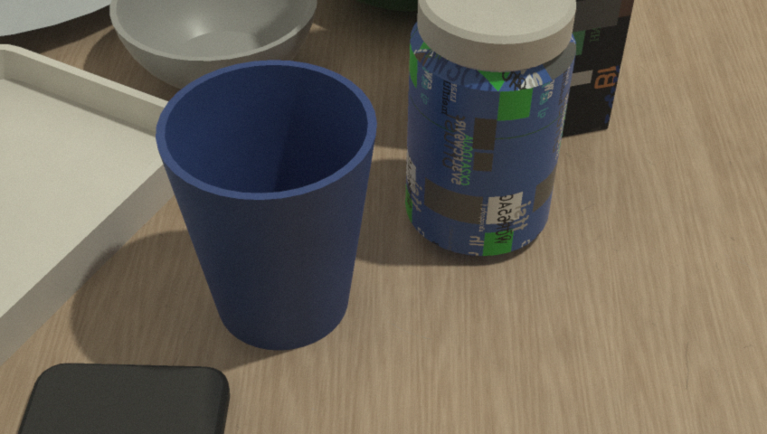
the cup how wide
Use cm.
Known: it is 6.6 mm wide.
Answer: About 6.6 cm, going by the photo. Is 6.6 mm a typo?
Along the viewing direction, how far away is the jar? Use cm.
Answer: Roughly 36.2 cm.
